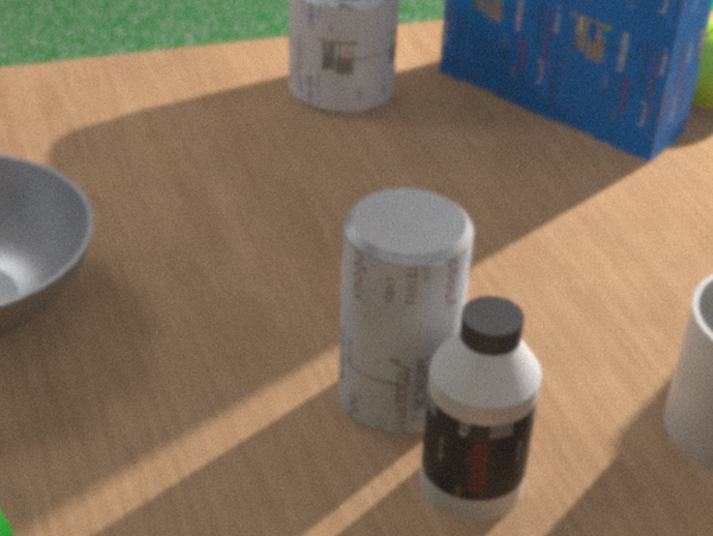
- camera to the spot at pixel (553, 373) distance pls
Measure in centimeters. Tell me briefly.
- 76.5 cm.
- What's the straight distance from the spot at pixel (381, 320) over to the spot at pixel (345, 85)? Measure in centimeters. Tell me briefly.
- Approximately 33.9 cm.
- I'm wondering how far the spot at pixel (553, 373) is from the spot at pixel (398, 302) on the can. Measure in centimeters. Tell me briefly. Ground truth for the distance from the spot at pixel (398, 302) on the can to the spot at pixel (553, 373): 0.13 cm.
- It looks closer to 14.7 cm, so I'd double-check that 0.13 cm.
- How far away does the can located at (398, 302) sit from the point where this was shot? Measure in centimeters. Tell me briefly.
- 66 cm or so.
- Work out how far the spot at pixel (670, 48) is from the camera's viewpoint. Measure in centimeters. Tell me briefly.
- Looks like 89.9 cm.
